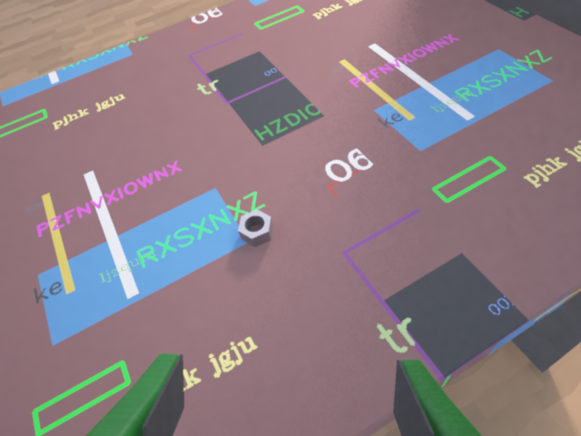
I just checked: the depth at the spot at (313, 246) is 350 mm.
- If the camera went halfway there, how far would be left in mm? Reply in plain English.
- That comes to 175 mm.
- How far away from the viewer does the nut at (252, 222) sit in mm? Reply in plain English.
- The camera is separated from the nut at (252, 222) by 365 mm.
